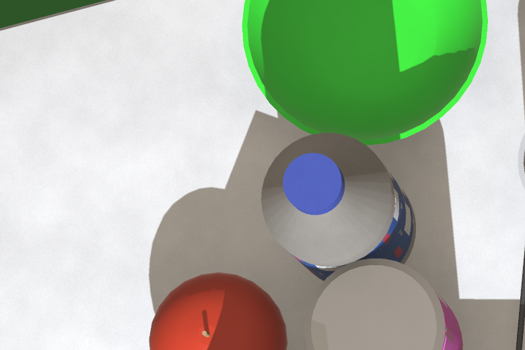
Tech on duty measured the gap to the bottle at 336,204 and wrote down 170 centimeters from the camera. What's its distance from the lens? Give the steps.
Distance = 170.0 cm (your figure)
No estimate is needed, so the answer is 170.0 cm.
